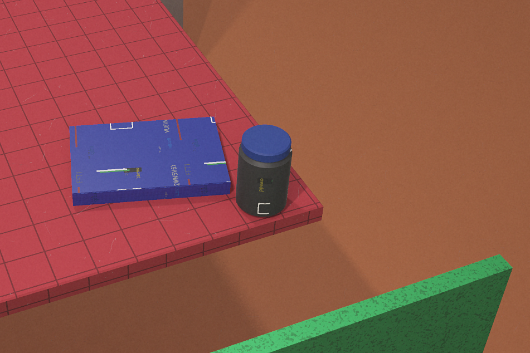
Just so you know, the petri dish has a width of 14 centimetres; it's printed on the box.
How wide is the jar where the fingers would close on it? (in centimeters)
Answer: Roughly 6.7 cm.
